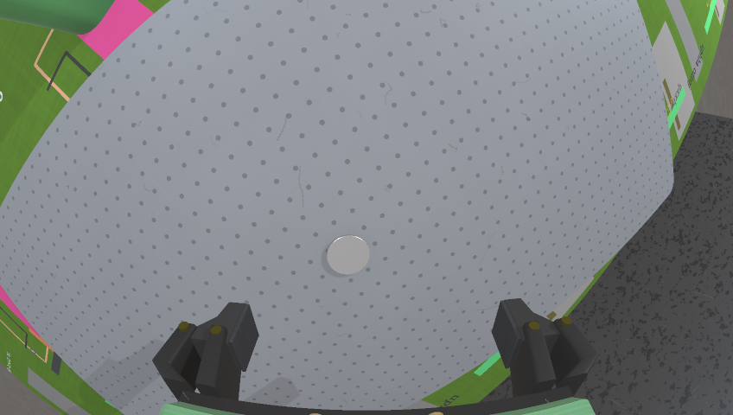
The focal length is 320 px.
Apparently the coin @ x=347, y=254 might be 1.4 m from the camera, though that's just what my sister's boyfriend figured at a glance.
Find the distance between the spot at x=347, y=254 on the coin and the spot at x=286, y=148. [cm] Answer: approx. 6.3 cm
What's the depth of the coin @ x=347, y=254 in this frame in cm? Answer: approx. 16.8 cm
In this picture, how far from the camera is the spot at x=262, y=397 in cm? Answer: approx. 19.4 cm
